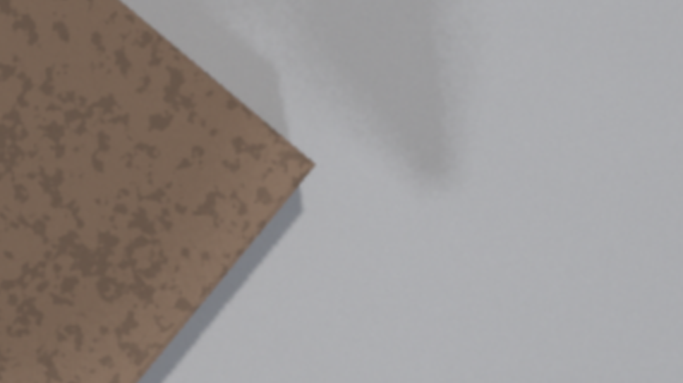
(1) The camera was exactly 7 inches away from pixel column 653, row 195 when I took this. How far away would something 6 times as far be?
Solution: It works out to 42 inches.
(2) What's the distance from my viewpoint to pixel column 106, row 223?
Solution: The camera is 5.5 inches from pixel column 106, row 223.
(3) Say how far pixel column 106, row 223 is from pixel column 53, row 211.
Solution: Straight line: 0.3 inches.
